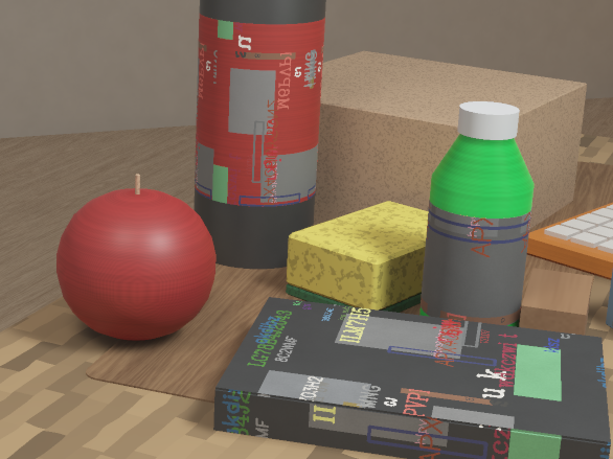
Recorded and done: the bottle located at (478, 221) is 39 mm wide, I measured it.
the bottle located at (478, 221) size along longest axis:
86 mm.
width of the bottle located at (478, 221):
39 mm.
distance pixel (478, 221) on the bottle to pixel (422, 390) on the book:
84 mm.
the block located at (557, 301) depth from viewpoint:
514 mm.
